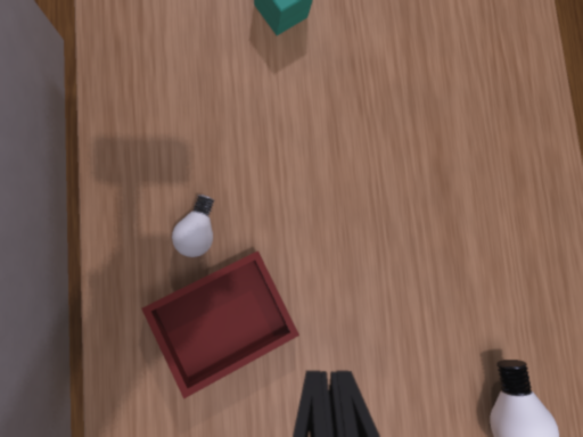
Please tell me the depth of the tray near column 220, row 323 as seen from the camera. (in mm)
about 354 mm

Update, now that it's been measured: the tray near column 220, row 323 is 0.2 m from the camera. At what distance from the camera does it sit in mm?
200 mm

